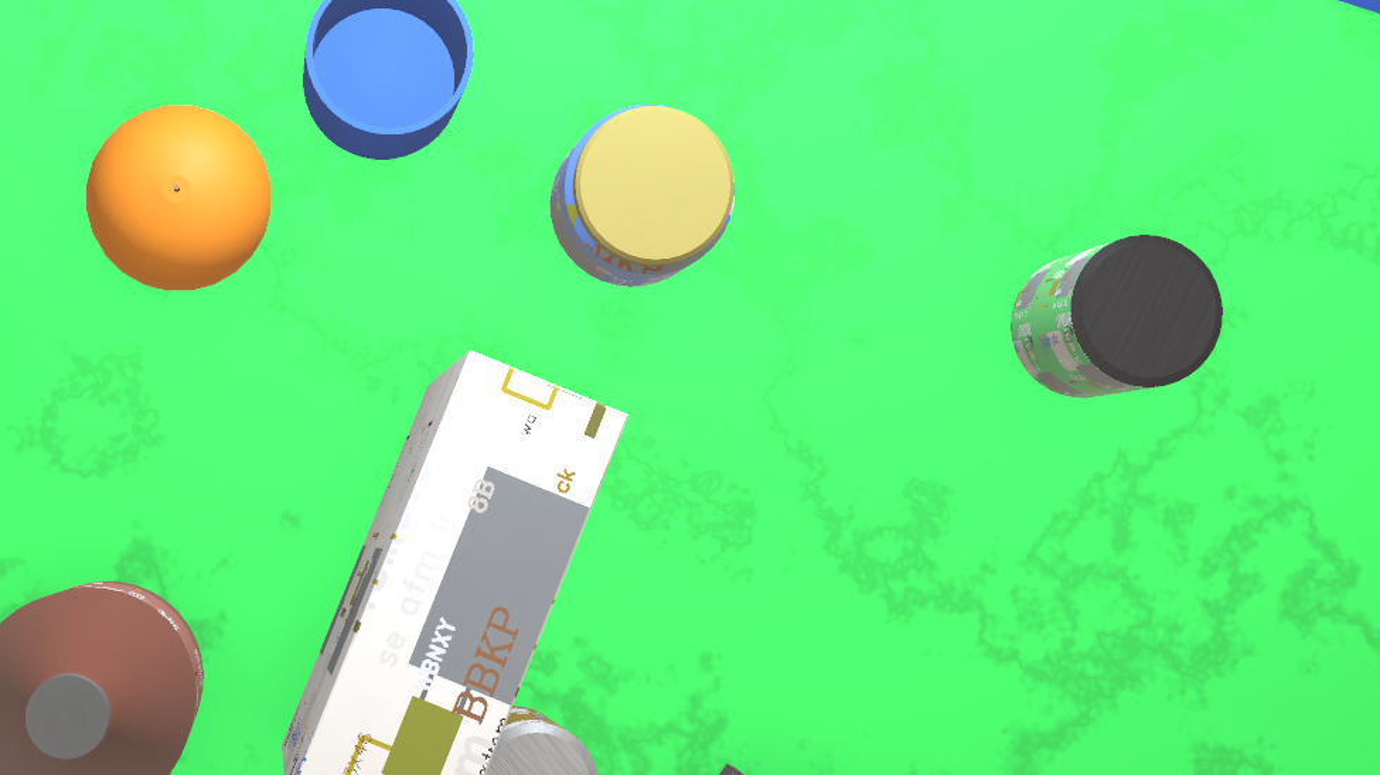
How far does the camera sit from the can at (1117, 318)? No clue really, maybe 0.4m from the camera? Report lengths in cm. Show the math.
Real span ≈ 6.4 cm
Opposite edges: (1093, 248), (1140, 389)
Span in the image = sqrt((1140 - 1093)^2 + (389 - 248)^2) = 149 px
Focal length ≈ 3260 px
Depth = focal length * real span / span in the image = 3260 * 6.4 / 149 = 140.0 cm
